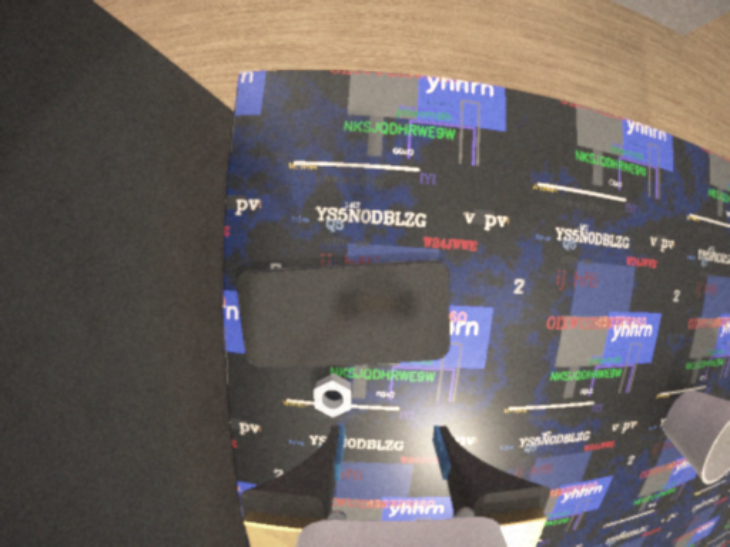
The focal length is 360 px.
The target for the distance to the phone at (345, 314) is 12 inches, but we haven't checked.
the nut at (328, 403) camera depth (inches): 10.1
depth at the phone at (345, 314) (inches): 9.7
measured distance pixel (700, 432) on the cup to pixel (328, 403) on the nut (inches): 13.4
